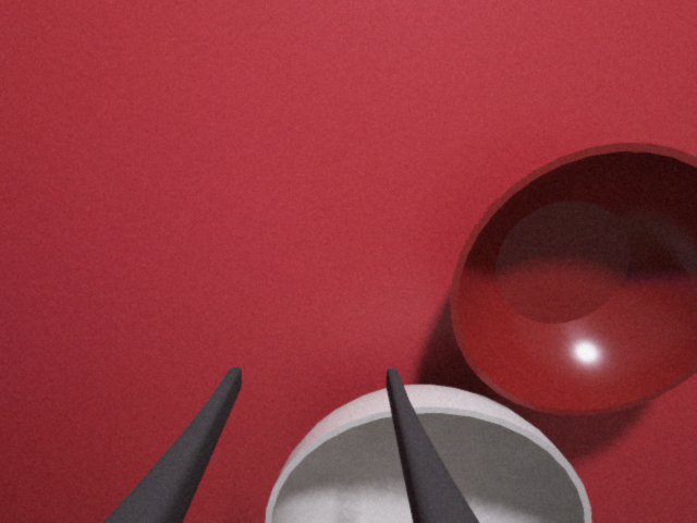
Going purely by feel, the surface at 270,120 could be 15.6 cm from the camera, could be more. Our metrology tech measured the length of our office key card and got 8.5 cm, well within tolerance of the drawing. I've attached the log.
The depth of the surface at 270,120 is 18.7 cm.
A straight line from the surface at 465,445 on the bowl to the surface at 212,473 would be 15.2 cm long.
